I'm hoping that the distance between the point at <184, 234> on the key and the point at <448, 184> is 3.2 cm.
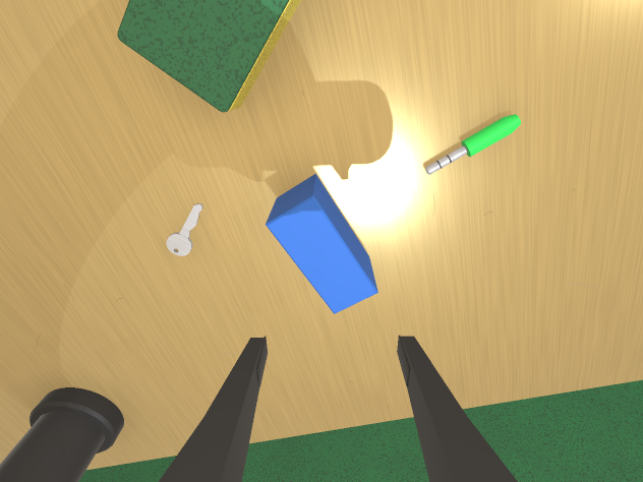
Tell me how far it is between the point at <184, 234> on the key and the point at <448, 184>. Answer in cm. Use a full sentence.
The point at <184, 234> on the key and the point at <448, 184> are 21.2 cm apart.
